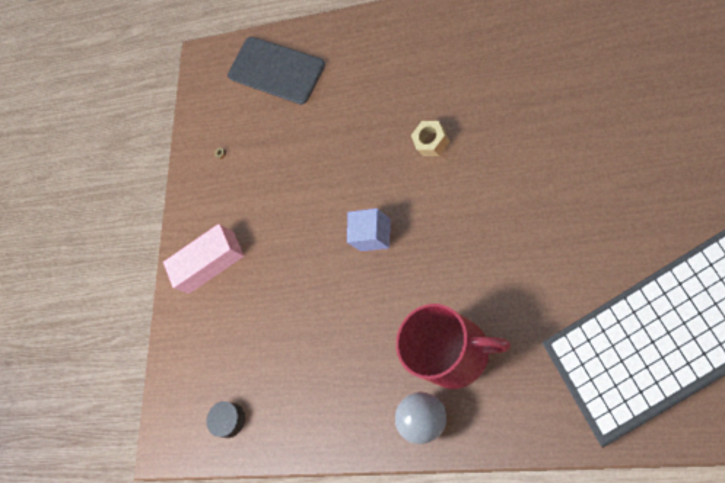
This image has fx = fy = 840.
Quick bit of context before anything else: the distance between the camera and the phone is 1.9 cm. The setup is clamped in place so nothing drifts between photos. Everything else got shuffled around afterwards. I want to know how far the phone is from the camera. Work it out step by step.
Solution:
1.9 cm can't be right, so I'll go by the picture.
Actual size: about 6.8 cm
Edges: (268, 92), (284, 46)
Size in pixels = sqrt((284 - 268)^2 + (92 - 46)^2) = 49 px
Distance = focal length * actual size / size in pixels = 840 * 6.8 / 49 = 116.6 cm
